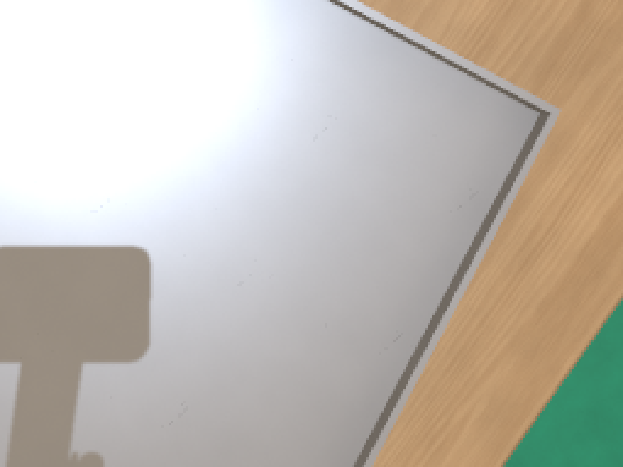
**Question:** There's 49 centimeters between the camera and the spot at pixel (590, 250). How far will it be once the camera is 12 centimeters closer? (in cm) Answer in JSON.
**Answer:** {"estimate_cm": 37}

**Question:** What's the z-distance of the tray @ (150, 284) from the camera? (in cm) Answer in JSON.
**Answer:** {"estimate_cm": 44.9}

